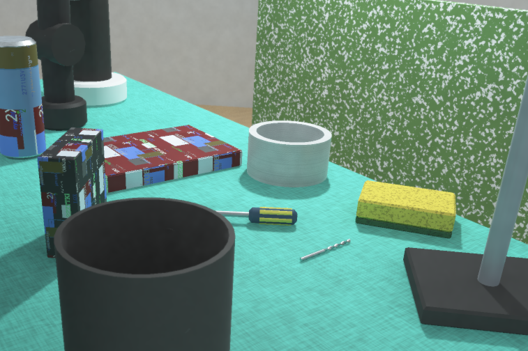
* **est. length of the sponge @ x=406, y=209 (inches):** 3.4
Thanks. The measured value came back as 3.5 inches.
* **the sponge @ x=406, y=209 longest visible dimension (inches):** 3.5
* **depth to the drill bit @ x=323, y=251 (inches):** 20.9
